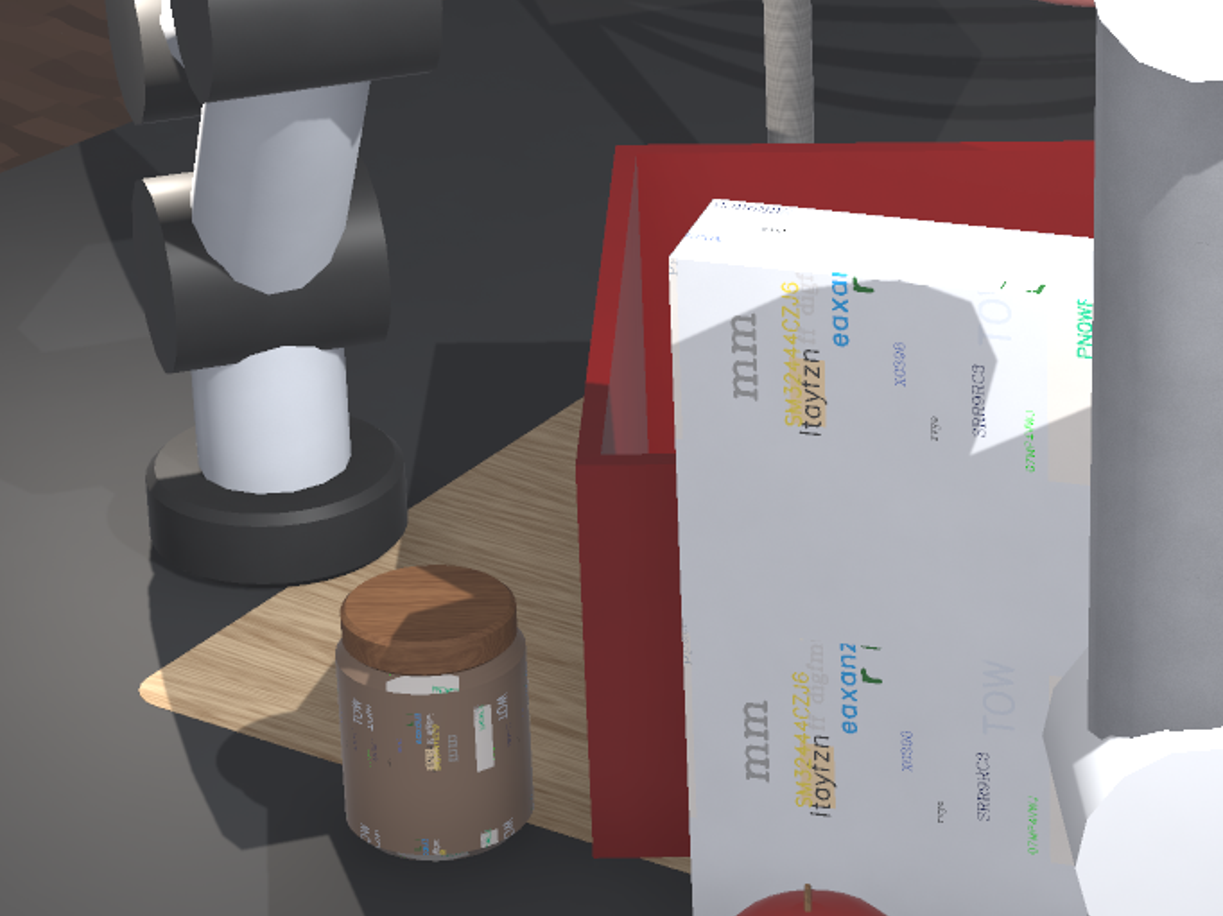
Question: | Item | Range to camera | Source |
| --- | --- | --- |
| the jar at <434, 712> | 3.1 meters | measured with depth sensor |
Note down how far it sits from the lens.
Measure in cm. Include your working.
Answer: Distance from the camera = 310.0 cm (from the question)
Answer: 310.0 cm
